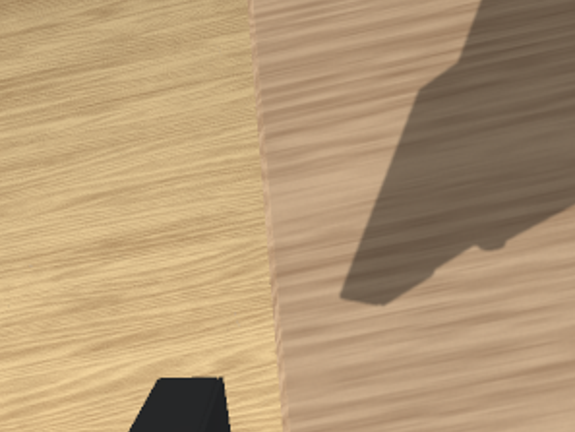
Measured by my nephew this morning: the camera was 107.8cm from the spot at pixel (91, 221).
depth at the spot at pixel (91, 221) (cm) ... 107.8
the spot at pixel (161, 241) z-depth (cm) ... 104.2
